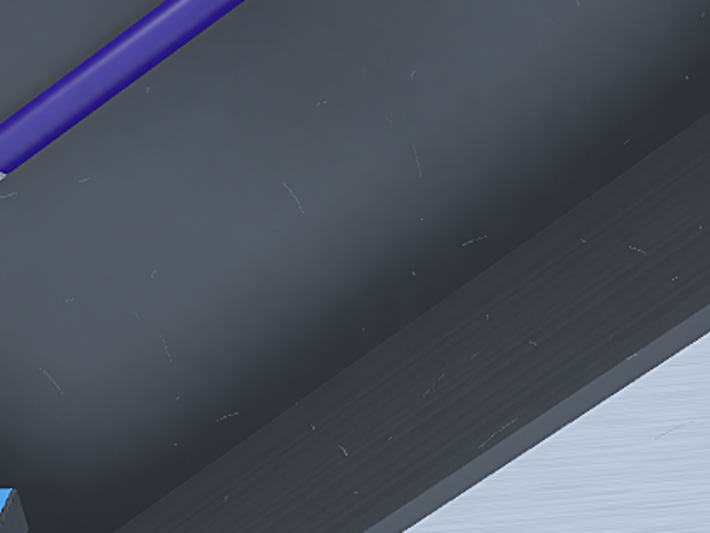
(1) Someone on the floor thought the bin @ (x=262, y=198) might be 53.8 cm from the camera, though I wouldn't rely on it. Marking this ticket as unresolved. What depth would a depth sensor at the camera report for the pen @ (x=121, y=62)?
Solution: Looks like 19.6 cm.
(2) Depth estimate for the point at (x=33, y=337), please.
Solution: It's roughly 23.1 cm from the lens.
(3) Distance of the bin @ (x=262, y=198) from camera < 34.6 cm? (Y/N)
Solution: Y
